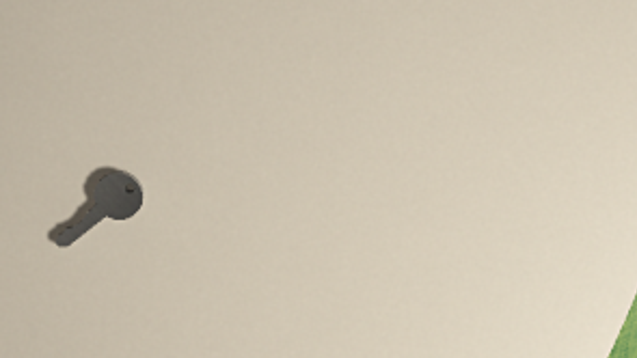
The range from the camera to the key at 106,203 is 7.7 inches.
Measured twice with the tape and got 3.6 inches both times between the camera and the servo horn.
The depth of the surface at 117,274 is 8.2 inches.
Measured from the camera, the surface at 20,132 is 7.2 inches away.
